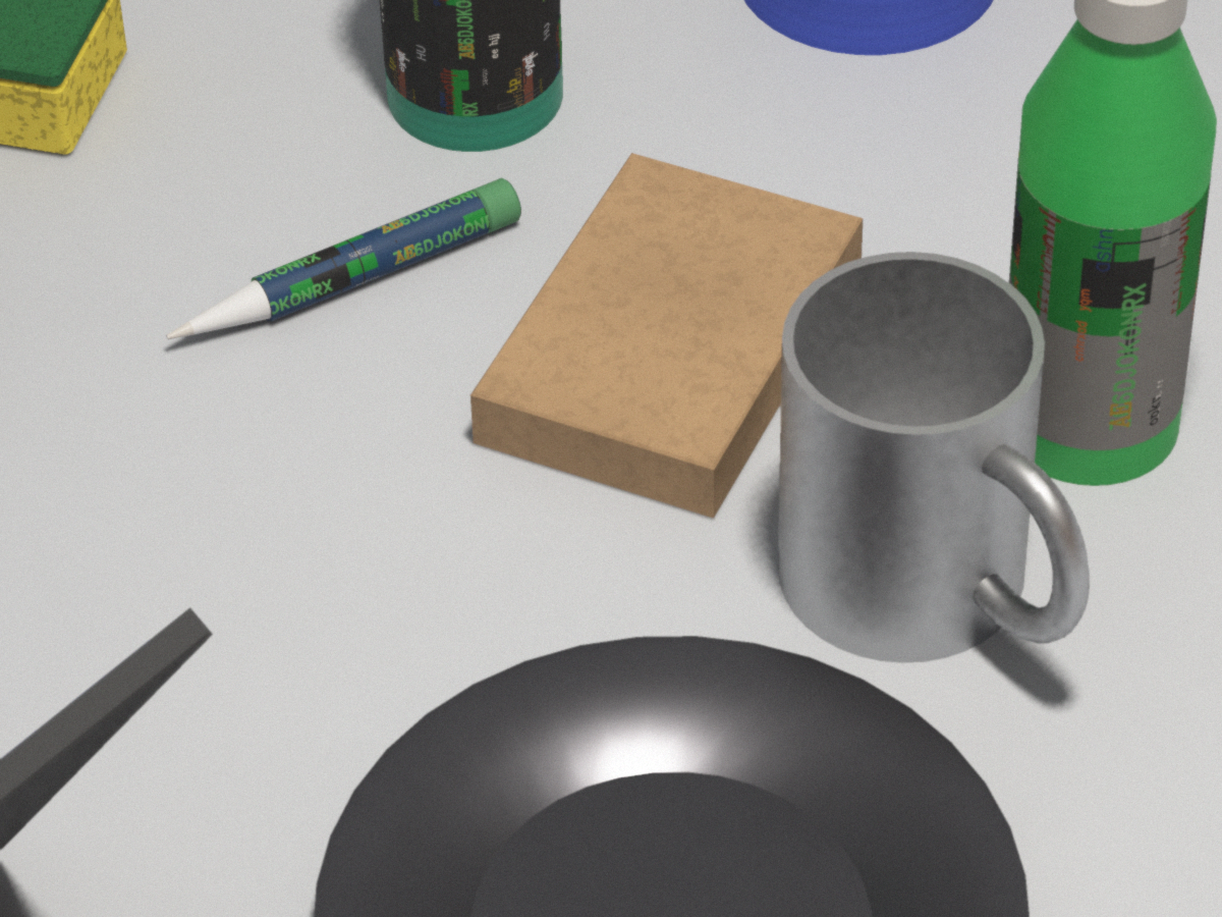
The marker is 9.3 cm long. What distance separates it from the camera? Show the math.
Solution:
Physical span ≈ 9.3 cm (from the question)
Edges: (167, 337), (517, 195)
Span in the image = √((517 - 167)² + (337 - 195)²) = 378 px
Focal length ≈ 3820 px
Depth = focal length · physical span / span in the image = 3820 · 9.3 / 378 = 94.0 cm
